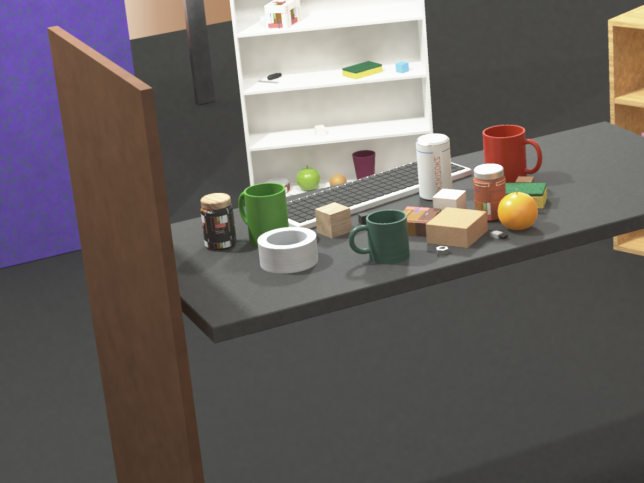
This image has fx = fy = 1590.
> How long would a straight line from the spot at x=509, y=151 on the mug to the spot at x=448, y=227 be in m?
A string stretched from the spot at x=509, y=151 on the mug to the spot at x=448, y=227 would measure 0.32 meters.
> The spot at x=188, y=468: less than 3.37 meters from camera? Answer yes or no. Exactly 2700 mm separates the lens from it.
Yes.
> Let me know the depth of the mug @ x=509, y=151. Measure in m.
The range from the camera to the mug @ x=509, y=151 is 3.11 meters.
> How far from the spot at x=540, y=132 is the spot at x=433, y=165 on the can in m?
Between the spot at x=433, y=165 on the can and the spot at x=540, y=132, the distance is 2.54 meters.
